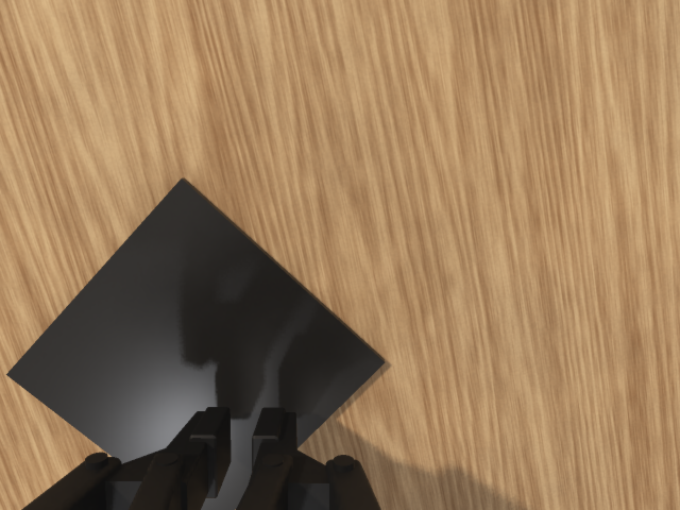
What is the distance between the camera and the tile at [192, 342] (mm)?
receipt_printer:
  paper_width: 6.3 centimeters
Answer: around 149 mm
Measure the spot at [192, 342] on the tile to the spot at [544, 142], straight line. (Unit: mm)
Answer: around 113 mm
